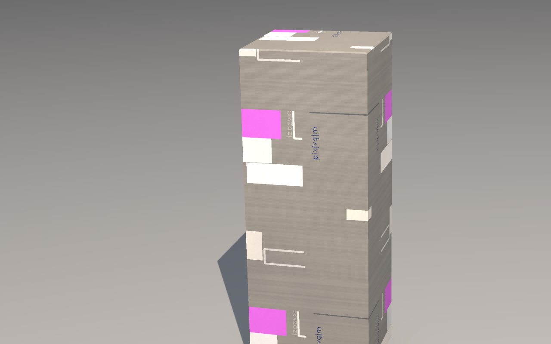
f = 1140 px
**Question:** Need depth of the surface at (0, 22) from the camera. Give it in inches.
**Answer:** 84.8 inches

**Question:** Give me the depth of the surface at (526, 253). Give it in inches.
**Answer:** 35.9 inches

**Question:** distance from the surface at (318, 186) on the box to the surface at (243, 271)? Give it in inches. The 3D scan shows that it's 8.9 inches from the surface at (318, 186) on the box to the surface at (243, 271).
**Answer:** 8.9 inches

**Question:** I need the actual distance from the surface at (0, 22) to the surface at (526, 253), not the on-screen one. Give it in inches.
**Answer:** 58 inches

